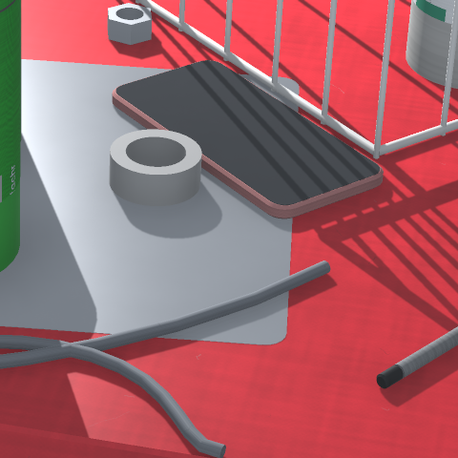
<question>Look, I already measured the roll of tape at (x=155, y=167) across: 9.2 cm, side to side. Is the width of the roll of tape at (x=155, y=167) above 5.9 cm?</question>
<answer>yep</answer>
